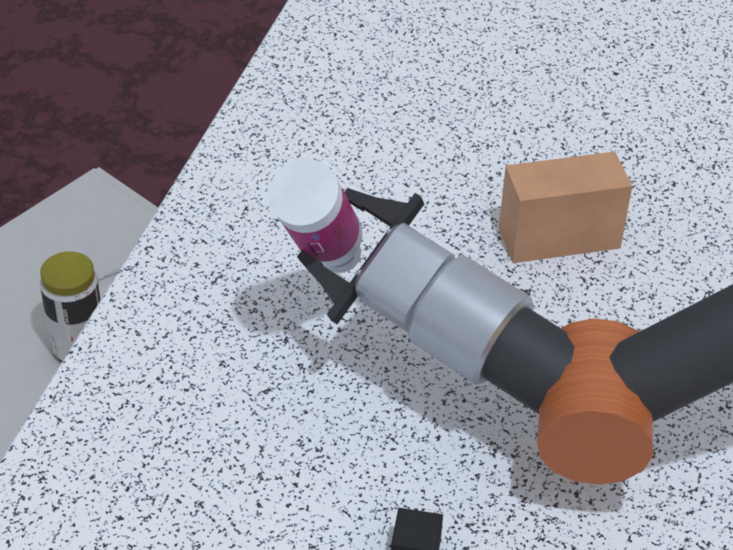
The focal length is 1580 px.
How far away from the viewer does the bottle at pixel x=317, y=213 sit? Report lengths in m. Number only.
1.018
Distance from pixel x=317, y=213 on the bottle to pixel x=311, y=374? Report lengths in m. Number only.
0.154
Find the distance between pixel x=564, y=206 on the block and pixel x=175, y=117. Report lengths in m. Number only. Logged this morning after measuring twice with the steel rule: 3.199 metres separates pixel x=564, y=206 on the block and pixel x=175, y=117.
3.199
